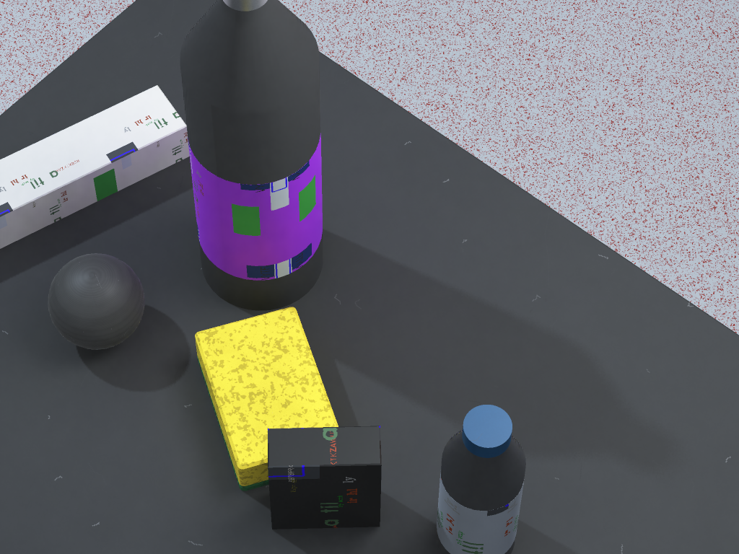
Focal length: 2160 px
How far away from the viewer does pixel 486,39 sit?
approximately 2.69m
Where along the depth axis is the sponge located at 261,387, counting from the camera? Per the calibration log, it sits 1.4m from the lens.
1.4m
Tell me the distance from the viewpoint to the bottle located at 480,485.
approximately 1.28m
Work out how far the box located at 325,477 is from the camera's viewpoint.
approximately 1.32m
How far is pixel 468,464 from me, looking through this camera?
approximately 1.27m
